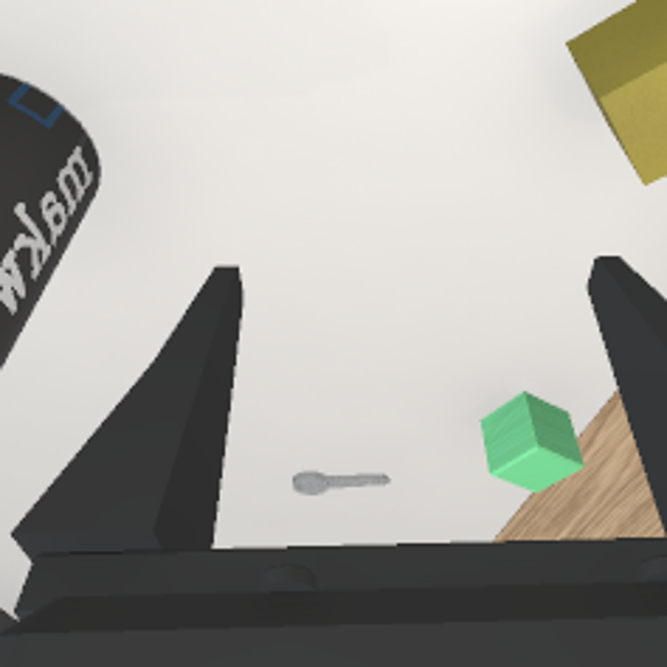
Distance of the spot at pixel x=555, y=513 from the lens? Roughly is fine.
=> 35 cm.
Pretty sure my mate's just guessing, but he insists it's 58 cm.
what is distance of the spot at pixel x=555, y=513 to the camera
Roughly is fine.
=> 35 cm.
